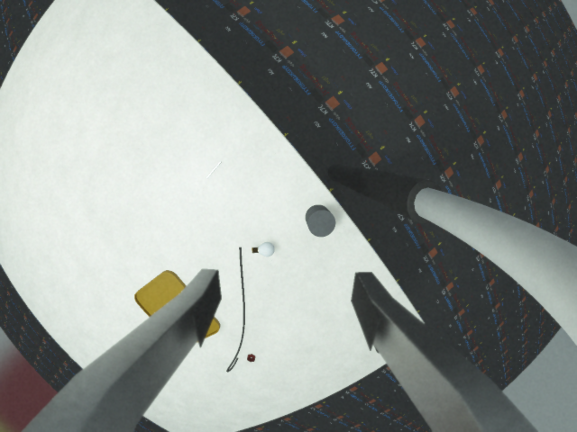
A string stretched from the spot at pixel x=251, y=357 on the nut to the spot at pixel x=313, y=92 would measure 114 cm.
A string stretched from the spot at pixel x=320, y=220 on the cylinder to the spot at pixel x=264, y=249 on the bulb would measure 11 cm.
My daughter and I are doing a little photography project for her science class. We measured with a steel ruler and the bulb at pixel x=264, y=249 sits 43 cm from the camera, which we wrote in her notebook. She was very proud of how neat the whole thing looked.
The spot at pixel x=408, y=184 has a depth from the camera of 44 cm.
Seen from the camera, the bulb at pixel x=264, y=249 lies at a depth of 43 cm.
